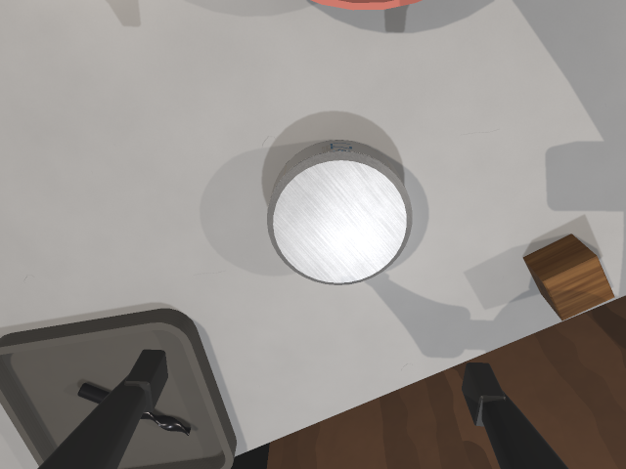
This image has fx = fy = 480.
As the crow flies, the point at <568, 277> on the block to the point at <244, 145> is 213 mm.
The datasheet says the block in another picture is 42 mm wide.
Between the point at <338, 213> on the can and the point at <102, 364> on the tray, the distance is 224 mm.
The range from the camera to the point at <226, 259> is 328 mm.
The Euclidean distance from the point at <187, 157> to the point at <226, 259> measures 73 mm.
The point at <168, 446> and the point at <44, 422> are 101 mm apart.
